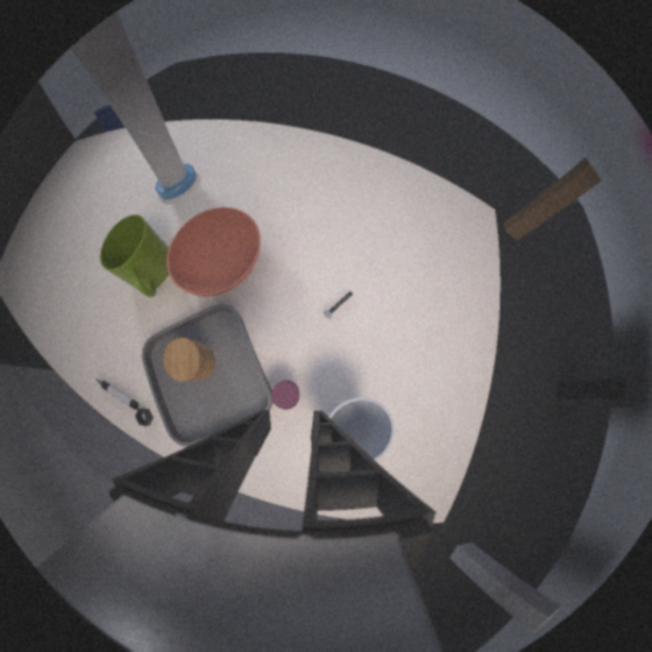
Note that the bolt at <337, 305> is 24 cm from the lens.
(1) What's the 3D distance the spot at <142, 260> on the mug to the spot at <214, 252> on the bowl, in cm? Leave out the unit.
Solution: 8.5
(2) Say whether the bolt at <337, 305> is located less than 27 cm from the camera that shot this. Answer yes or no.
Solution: yes
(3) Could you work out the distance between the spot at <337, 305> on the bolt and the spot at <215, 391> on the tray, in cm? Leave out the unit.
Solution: 15.2
